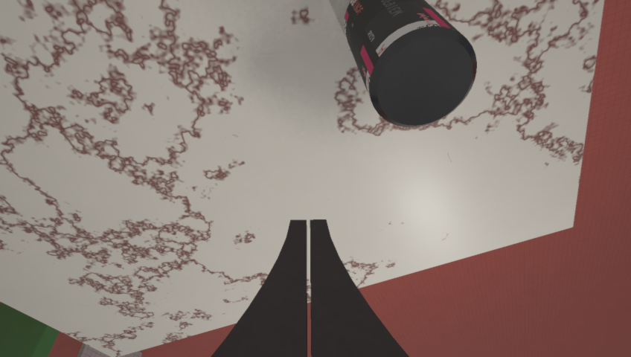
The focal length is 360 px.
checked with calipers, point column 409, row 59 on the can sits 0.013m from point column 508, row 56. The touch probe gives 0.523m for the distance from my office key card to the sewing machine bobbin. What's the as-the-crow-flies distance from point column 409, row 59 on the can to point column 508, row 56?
I think there's been a mix-up: it looks like 0.193m, not 0.013m.
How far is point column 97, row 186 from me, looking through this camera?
Looks like 0.404m.
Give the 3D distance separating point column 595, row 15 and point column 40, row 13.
approx 0.471m
